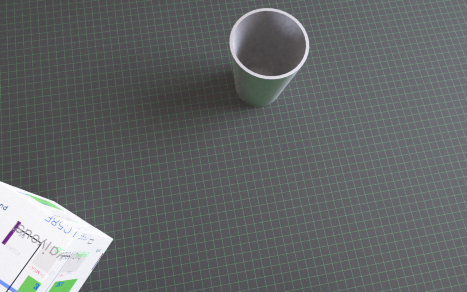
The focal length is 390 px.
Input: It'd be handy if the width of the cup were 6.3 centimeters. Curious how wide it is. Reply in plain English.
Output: The width of the cup is 7.5 centimeters.
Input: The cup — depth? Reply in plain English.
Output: The distance from the camera to the cup is 44.9 centimeters.
